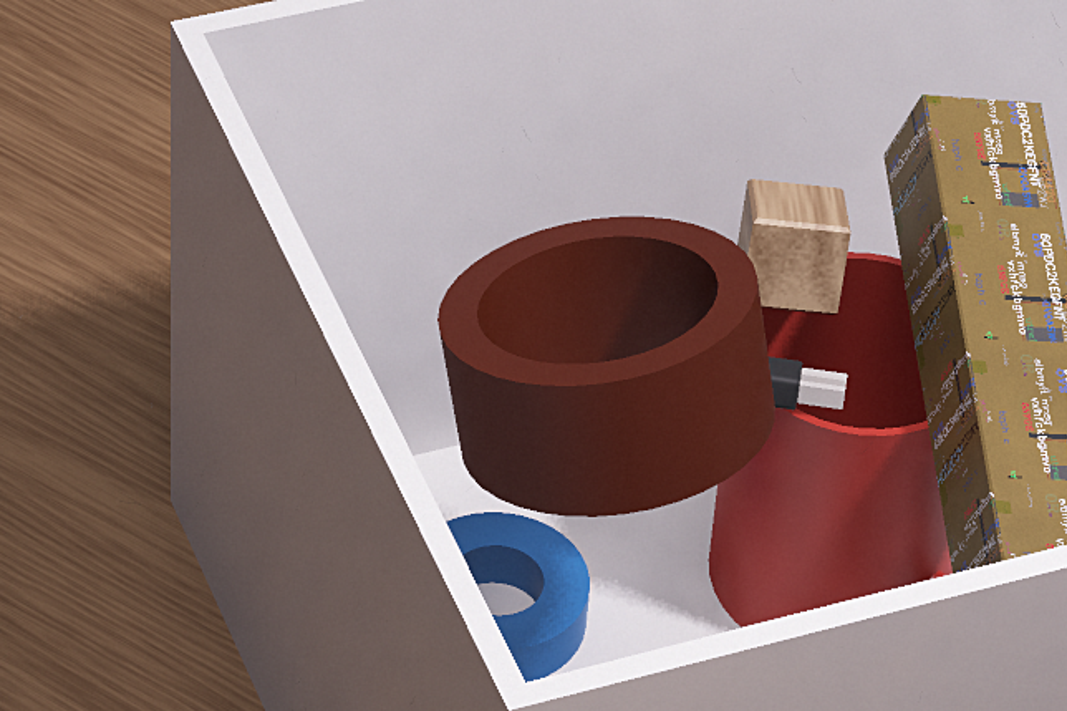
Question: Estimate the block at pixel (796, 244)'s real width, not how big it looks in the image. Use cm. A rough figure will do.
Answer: 4 centimetres.

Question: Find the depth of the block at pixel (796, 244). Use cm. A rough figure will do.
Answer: 160 centimetres.

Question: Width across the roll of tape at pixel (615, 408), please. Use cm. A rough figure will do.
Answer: 10 centimetres.

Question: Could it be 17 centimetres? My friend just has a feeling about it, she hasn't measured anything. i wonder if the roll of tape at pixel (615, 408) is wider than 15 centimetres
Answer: Nope.

